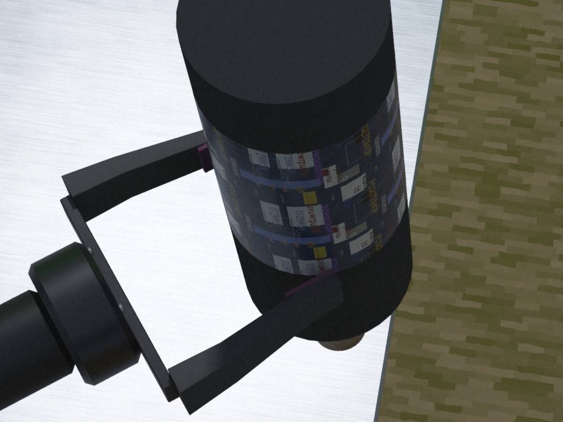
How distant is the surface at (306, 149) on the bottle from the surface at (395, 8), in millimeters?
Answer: 587 millimeters
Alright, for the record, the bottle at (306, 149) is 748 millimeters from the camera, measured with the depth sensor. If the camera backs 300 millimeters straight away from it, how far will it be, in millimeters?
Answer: 1048 millimeters
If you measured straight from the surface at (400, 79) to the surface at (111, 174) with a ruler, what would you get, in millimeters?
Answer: 450 millimeters
